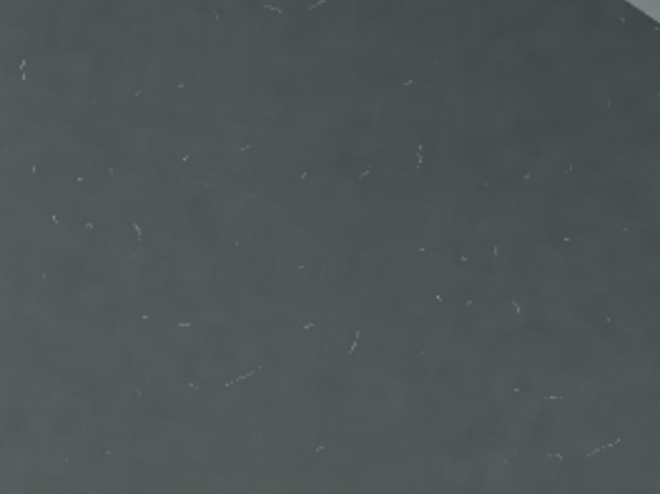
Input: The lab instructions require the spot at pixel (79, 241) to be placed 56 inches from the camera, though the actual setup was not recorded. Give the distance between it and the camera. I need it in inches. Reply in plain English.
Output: The spot at pixel (79, 241) is at a depth of 36 inches.
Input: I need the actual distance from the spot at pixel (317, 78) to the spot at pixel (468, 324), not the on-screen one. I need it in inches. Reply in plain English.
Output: Going straight from the spot at pixel (317, 78) to the spot at pixel (468, 324) covers 8 inches.
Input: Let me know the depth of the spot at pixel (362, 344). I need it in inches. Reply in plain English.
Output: The camera sees the spot at pixel (362, 344) at a depth of 37 inches.
